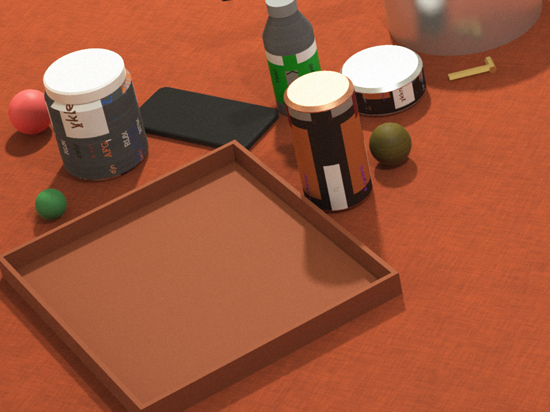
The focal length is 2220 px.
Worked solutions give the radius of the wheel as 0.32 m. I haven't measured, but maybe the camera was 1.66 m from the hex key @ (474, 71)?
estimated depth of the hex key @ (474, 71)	2.25 m
